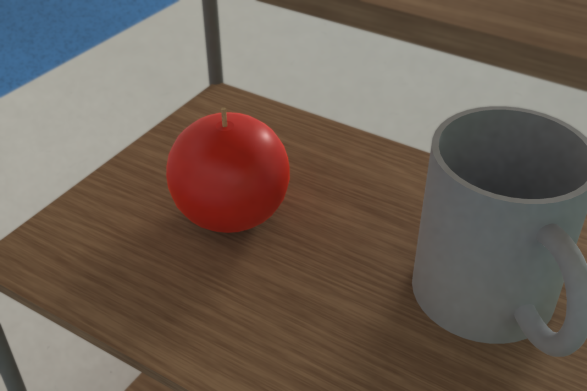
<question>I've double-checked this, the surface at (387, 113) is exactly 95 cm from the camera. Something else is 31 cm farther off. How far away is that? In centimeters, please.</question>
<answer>126 cm</answer>
